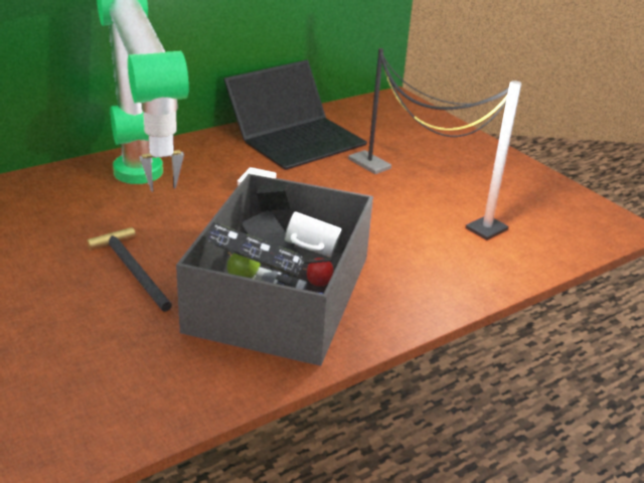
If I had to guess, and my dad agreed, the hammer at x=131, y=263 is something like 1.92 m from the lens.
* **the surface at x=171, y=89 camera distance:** 1.64 m
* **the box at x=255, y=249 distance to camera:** 1.52 m
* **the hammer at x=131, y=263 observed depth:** 1.76 m
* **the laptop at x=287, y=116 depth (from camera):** 2.43 m
